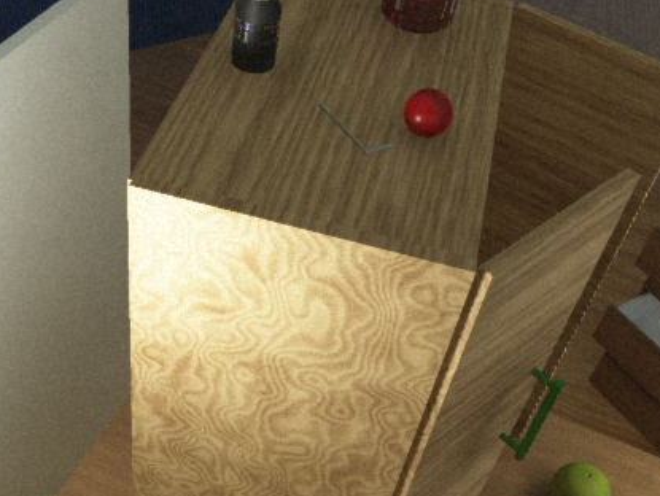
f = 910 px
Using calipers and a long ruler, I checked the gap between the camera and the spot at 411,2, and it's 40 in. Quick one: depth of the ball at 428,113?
34.2 in
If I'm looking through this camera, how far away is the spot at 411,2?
40 in
